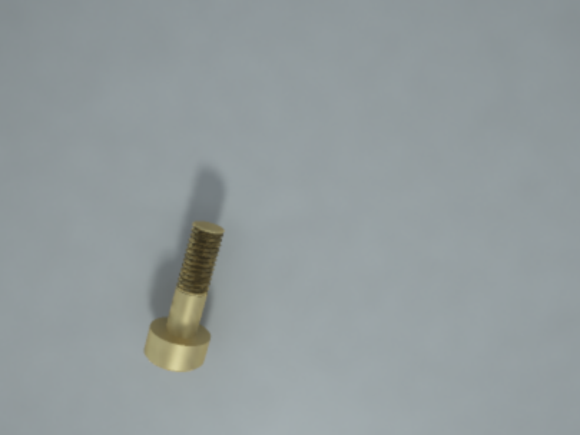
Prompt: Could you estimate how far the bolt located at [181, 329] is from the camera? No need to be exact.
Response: It's roughly 0.25m from the lens.

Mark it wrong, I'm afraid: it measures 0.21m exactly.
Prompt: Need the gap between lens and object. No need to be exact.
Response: That's 0.21m.

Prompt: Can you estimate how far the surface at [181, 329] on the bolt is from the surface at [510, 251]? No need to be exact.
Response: Straight line: 0.14m.

